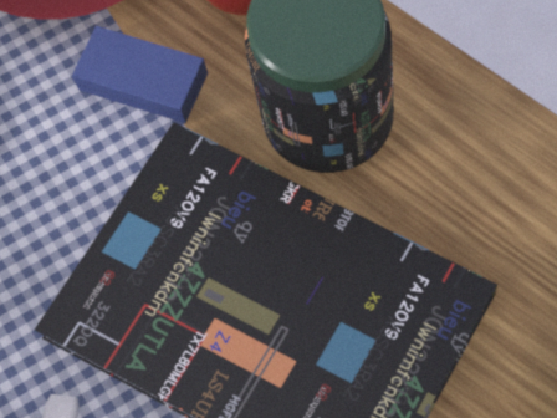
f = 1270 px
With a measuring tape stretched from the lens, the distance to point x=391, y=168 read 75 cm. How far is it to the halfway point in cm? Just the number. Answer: 37.5
